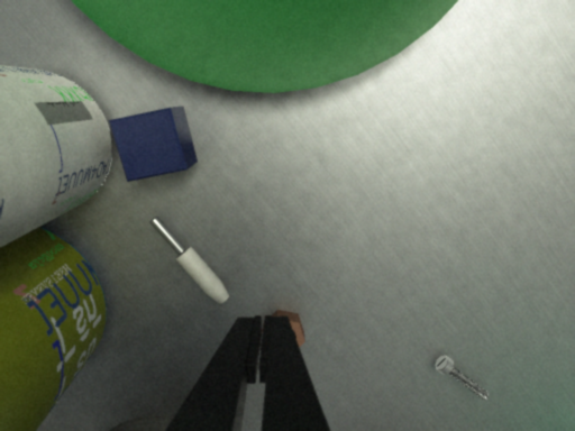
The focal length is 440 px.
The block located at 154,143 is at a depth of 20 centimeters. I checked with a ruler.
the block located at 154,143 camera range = 20 centimeters.
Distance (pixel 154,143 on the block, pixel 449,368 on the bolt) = 20.2 centimeters.
